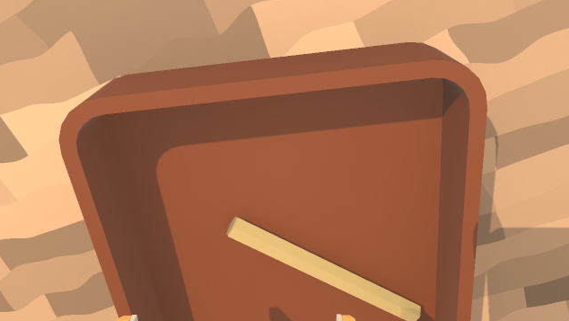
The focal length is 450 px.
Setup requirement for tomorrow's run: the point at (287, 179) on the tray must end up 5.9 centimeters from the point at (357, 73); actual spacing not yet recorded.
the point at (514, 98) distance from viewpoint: 11.9 centimeters.
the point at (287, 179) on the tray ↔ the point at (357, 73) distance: 4.1 centimeters.
